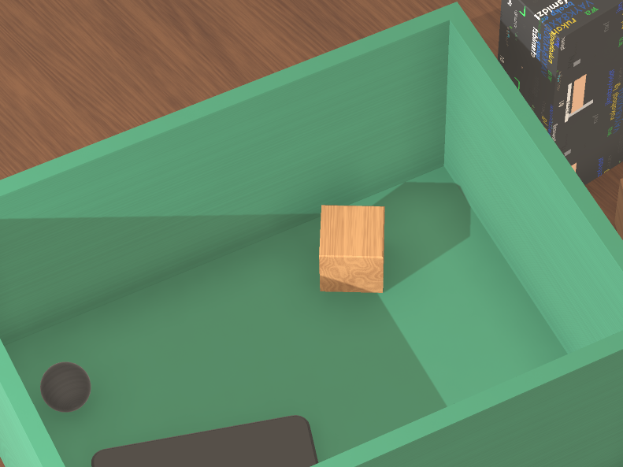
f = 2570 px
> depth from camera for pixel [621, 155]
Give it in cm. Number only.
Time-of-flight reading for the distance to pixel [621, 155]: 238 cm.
238
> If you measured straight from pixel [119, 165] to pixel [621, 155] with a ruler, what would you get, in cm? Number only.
50
